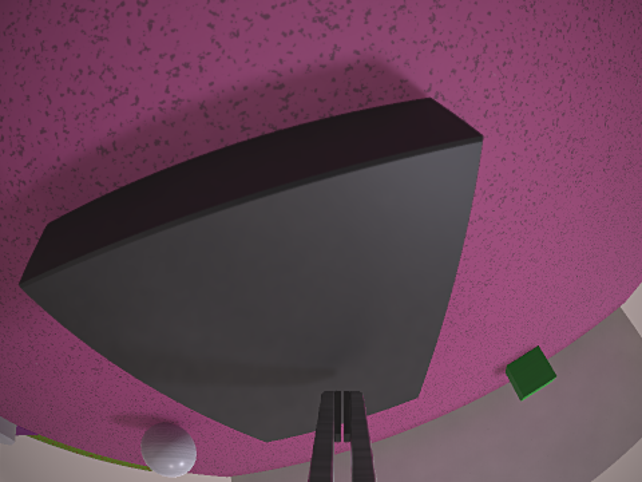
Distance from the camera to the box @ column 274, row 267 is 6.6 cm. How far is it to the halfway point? 3.3 cm.
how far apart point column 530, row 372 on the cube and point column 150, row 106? 43.4 cm.
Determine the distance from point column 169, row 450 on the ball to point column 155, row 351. 14.8 cm.
